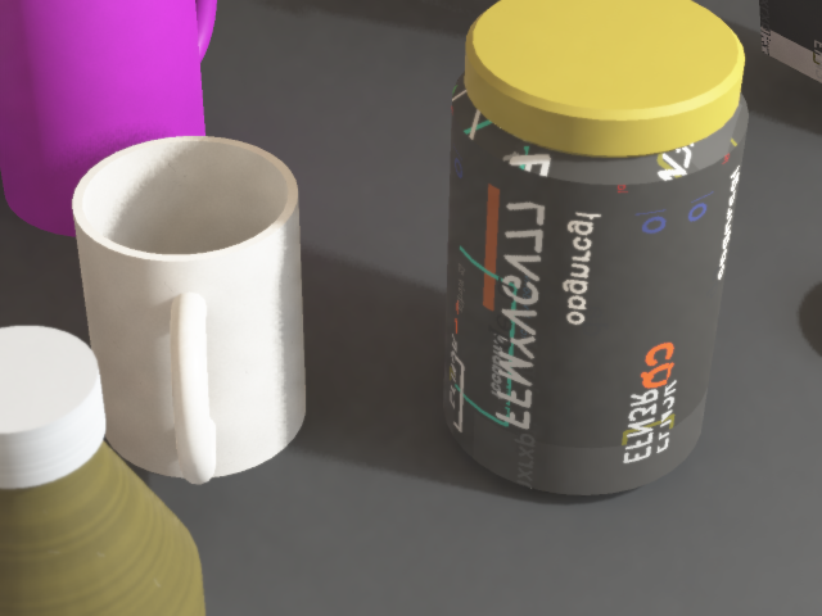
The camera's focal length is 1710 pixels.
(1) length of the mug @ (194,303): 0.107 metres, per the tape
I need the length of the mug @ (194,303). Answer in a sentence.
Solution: The longest visible dimension of the mug @ (194,303) is 0.107 metres.
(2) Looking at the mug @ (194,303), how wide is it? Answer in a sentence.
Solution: Edge to edge, the mug @ (194,303) spans 0.065 metres.
